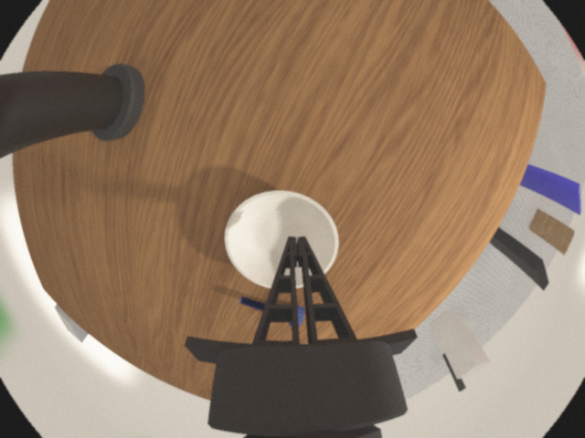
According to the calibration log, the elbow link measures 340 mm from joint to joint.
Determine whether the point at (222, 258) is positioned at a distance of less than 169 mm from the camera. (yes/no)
No.
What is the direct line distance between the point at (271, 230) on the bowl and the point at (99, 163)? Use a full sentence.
The point at (271, 230) on the bowl and the point at (99, 163) are 246 mm apart.
